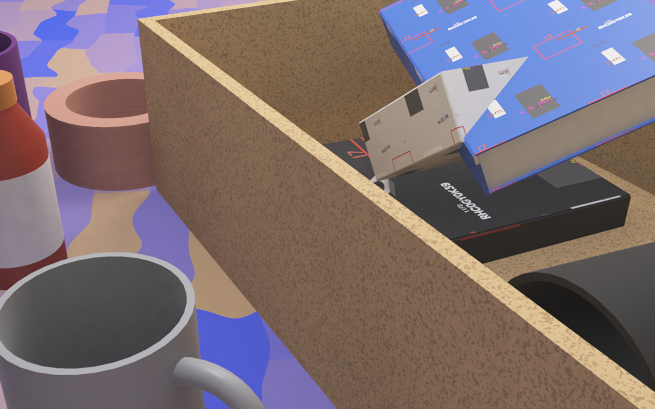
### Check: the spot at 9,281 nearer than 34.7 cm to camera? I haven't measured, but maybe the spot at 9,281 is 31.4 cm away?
no

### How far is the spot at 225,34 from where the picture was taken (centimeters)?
50.6

